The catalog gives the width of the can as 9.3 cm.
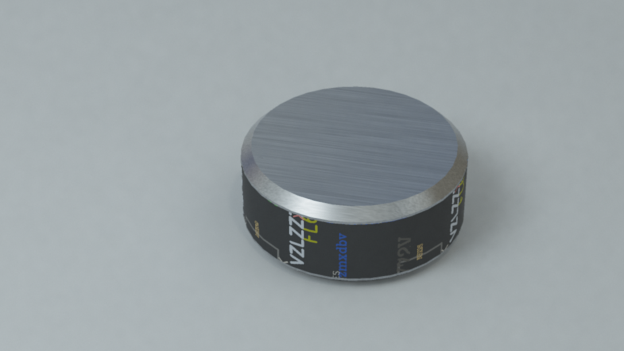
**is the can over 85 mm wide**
yes

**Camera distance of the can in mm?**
581 mm

